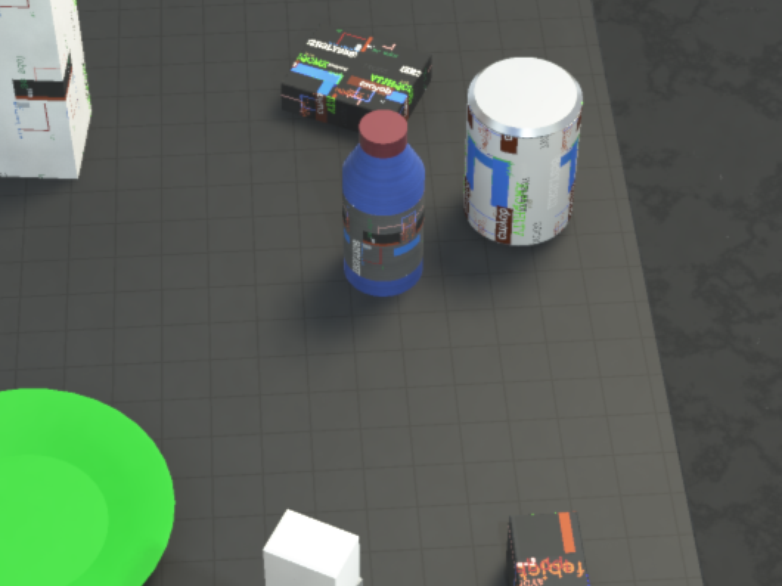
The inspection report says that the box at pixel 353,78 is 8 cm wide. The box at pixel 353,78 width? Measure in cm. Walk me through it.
True size ≈ 8.0 cm (from the question)
So the width is 8.0 cm.
